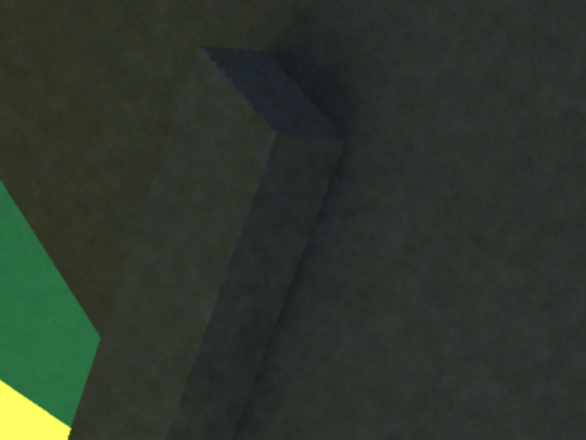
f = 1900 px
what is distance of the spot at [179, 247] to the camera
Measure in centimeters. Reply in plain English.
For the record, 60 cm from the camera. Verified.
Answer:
Using the given value, 60cm.
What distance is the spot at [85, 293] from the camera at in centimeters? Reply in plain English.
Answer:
Depth: 71.1cm.
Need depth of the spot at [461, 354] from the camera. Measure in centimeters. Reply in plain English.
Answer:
That's 52.3cm.
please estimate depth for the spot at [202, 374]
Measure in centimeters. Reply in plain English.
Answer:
59.6cm from the camera.
